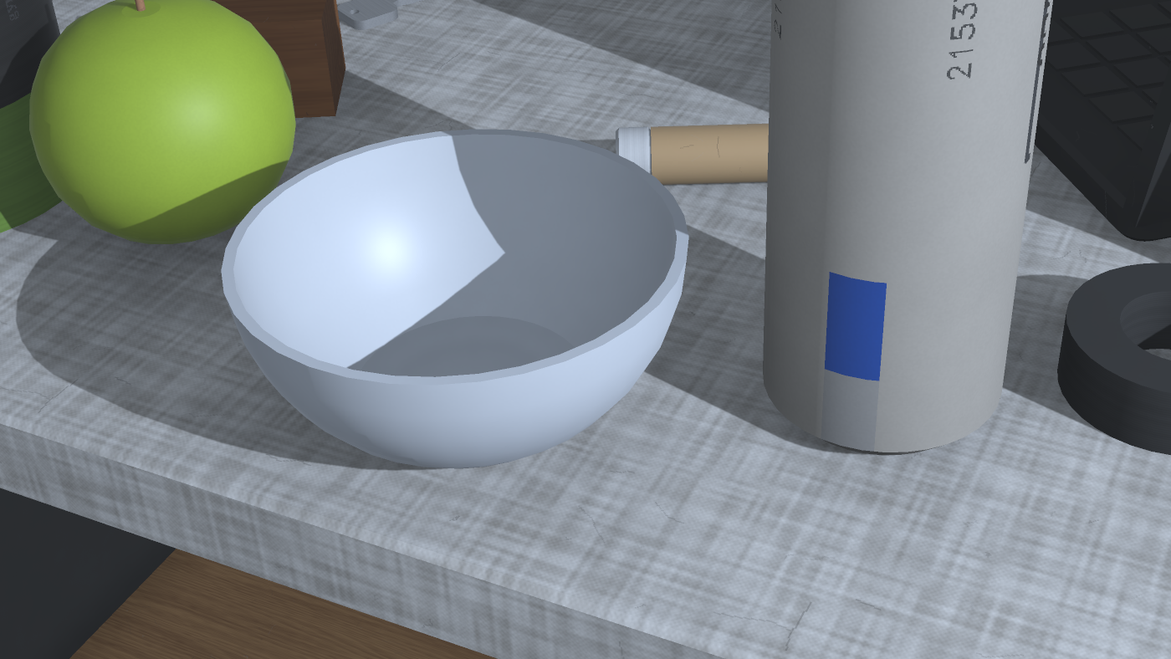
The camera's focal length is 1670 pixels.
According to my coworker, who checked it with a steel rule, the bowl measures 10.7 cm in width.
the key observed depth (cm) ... 63.6
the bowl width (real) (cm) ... 10.7
